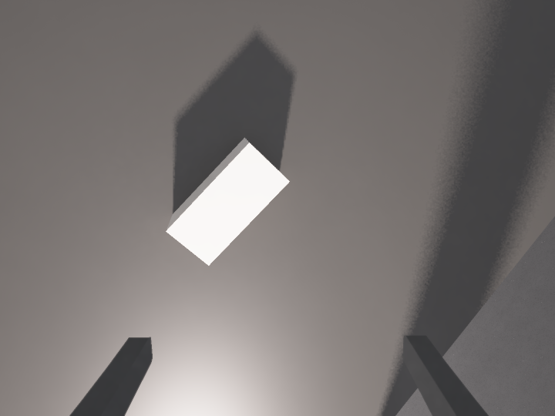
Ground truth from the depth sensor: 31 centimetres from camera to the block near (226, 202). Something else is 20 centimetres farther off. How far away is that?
51 centimetres

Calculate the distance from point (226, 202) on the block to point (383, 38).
20.4 centimetres

